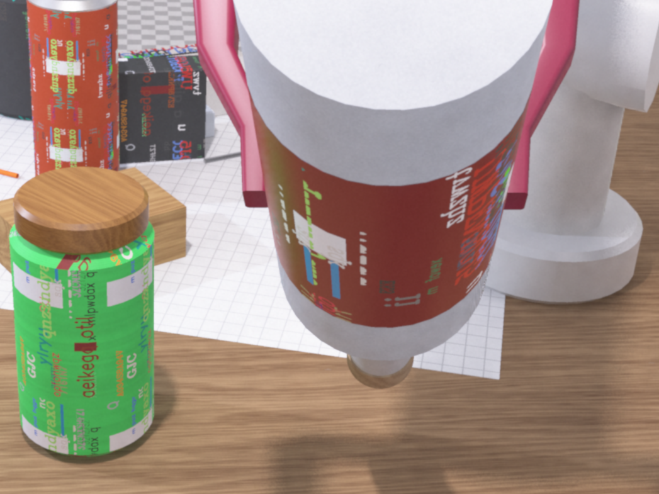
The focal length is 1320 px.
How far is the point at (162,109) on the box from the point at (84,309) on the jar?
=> 32.6 centimeters
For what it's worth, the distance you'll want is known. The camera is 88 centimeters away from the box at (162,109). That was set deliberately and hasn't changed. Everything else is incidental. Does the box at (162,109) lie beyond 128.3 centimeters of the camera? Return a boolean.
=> false
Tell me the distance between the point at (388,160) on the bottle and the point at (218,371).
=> 38.8 centimeters
